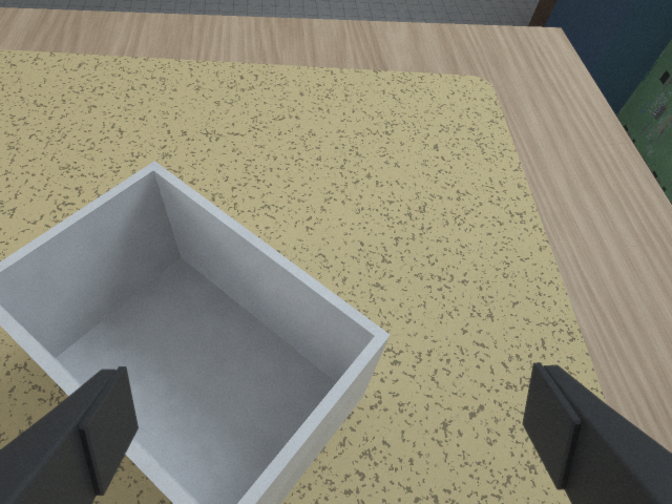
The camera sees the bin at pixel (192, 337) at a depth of 10 inches.
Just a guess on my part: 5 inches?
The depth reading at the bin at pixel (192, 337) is 10 inches.
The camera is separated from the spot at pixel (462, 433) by 10 inches.
